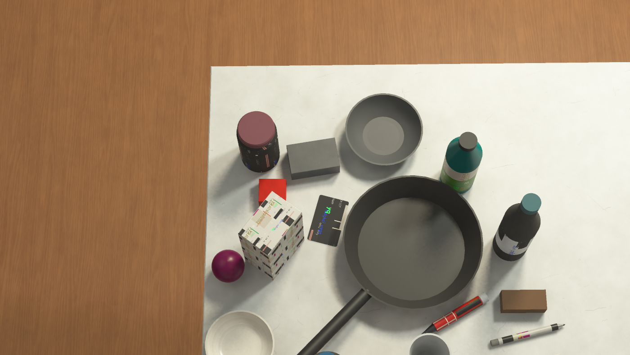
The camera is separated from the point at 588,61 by 3.03 m.
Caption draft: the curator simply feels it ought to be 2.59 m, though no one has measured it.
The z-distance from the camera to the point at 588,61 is 3.03 m.
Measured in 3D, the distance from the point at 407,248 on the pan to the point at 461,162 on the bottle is 0.19 m.
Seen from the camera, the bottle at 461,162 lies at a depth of 1.86 m.
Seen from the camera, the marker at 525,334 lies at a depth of 1.89 m.
